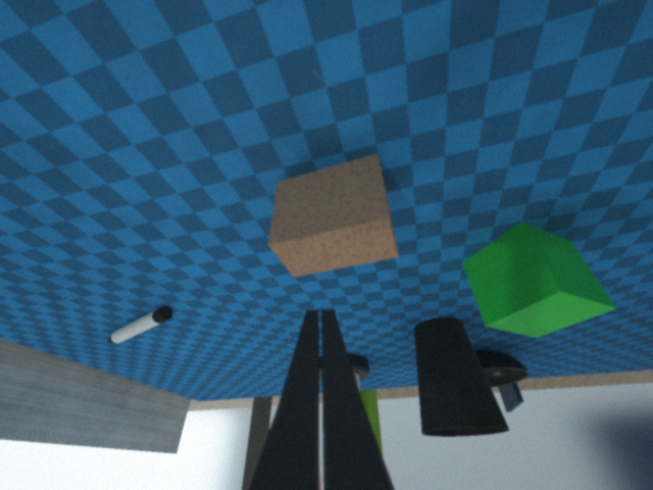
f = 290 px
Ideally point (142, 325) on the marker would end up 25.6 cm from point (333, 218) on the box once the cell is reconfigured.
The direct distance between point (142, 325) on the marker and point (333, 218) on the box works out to 28.2 cm.
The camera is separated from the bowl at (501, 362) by 38.2 cm.
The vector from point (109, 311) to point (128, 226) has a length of 16.7 cm.
